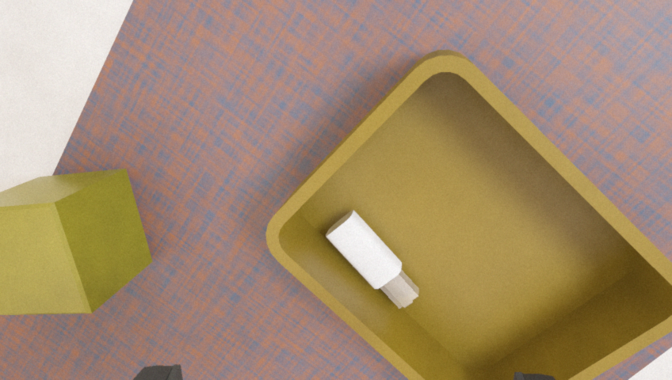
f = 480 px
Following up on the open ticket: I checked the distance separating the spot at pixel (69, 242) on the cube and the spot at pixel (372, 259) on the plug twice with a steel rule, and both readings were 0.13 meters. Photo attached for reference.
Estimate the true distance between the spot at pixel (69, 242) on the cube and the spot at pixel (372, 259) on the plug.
0.13 meters.
